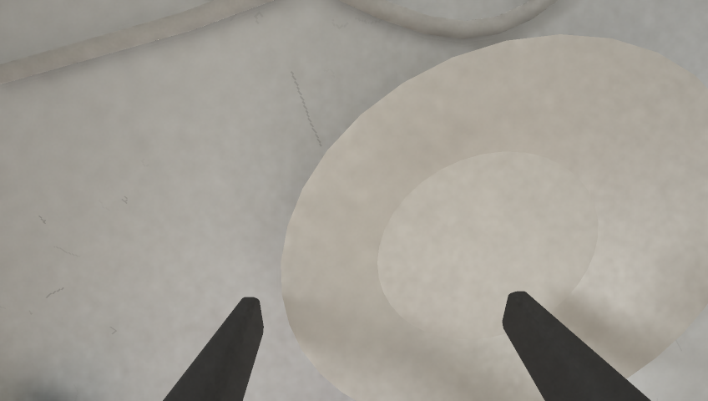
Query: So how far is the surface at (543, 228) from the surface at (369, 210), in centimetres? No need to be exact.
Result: 6cm
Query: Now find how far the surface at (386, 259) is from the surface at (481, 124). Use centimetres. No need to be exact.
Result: 5cm
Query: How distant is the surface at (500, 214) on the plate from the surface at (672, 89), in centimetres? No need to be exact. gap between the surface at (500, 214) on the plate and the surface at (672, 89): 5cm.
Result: 5cm
